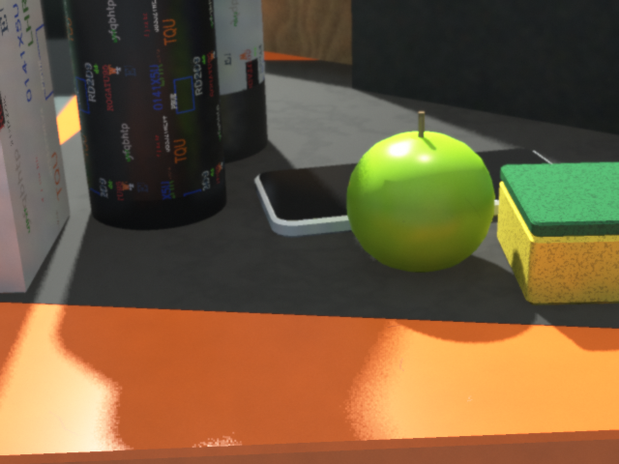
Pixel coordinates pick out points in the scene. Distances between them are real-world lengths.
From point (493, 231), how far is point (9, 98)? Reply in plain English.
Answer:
~217 mm
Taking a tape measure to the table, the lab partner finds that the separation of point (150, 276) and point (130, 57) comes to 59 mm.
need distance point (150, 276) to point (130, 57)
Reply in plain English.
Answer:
I'll go with the given 59 mm.
